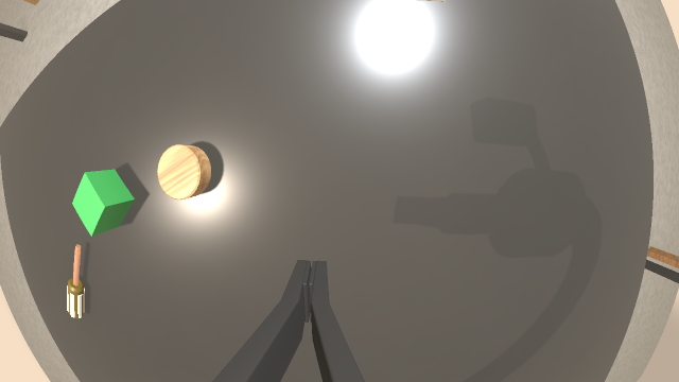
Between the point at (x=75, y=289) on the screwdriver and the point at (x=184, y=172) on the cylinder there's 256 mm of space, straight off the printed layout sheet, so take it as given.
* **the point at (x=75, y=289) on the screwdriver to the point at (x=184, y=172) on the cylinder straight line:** 256 mm.
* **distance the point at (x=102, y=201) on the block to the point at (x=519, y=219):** 375 mm.
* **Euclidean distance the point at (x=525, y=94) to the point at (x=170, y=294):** 397 mm.
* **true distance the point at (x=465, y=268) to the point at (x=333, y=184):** 140 mm.
